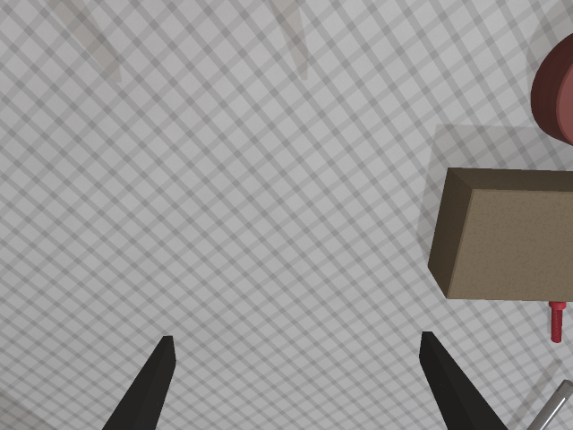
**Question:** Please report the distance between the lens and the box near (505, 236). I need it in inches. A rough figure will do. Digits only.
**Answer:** 8

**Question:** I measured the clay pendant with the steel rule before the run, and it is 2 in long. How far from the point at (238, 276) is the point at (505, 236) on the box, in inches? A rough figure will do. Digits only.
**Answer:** 6

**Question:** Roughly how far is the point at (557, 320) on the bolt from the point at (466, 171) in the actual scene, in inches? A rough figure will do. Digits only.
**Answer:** 5

